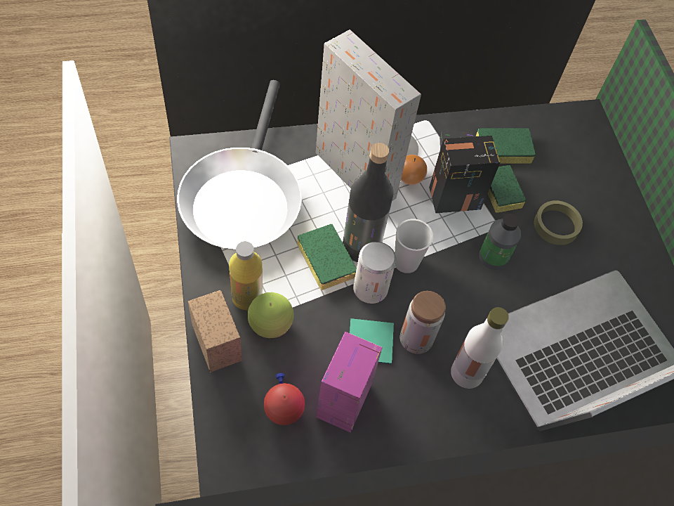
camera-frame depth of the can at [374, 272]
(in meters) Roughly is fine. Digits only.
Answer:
1.4
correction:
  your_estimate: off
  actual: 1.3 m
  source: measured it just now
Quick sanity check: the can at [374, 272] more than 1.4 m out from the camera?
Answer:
No.
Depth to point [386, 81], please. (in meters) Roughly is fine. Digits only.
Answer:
1.3
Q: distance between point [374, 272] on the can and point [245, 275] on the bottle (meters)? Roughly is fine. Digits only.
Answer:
0.2
